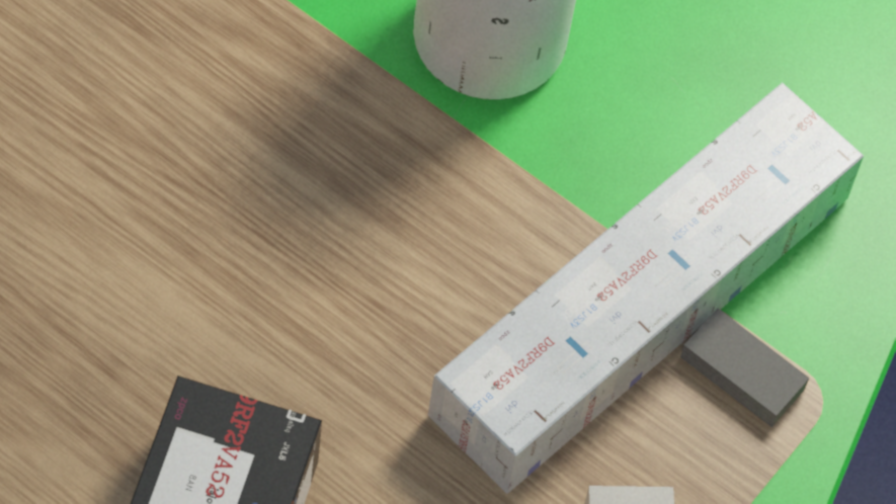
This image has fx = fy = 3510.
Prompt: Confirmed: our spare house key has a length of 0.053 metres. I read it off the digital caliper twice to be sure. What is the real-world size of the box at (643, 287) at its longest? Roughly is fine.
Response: about 0.2 metres

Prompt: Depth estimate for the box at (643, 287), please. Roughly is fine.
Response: about 1.4 metres

